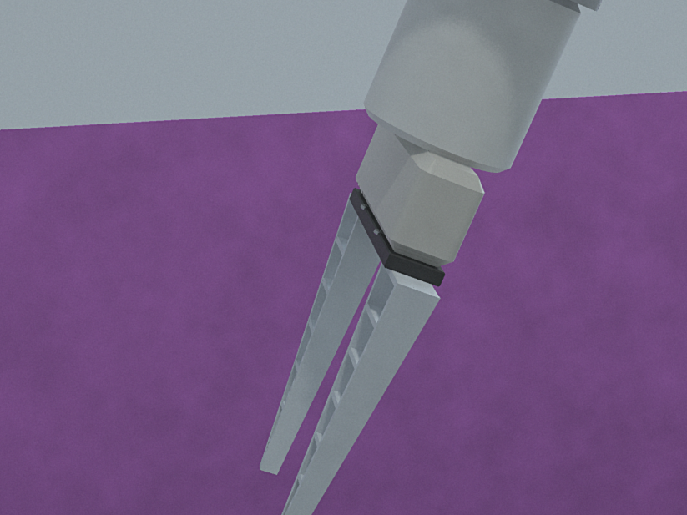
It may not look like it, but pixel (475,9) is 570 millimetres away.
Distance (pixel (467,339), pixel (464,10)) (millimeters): 885
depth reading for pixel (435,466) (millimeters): 1438
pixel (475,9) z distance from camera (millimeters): 570
